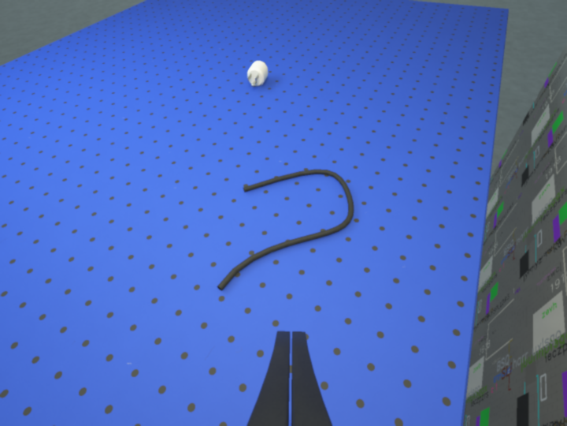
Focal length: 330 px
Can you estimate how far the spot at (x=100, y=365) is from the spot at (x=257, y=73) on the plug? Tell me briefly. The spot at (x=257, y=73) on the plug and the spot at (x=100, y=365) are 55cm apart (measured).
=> 55cm
